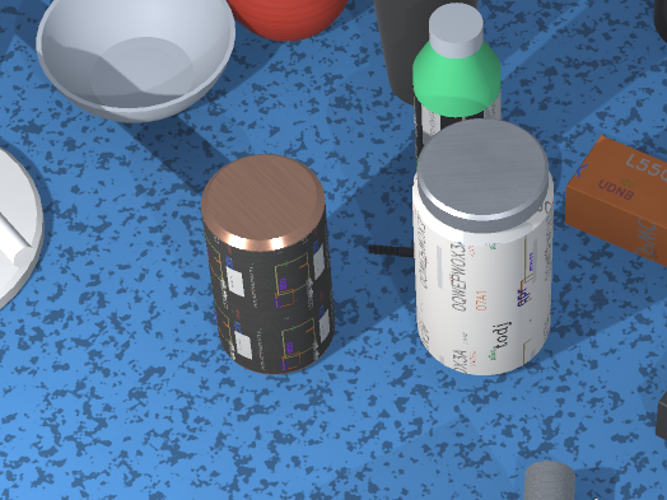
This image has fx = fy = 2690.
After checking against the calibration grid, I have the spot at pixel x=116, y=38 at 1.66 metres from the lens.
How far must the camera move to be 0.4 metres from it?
Going by the figure you gave, it's 1.26 metres.
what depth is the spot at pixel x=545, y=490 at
The camera is 1.42 metres from the spot at pixel x=545, y=490.
